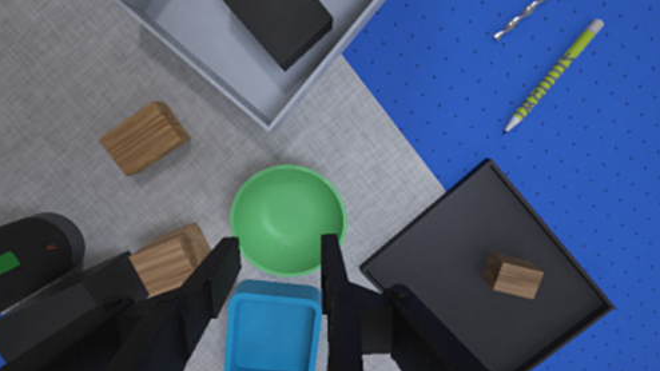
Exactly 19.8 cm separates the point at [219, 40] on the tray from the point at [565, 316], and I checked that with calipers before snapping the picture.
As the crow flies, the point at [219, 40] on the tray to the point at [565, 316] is 19.8 cm.
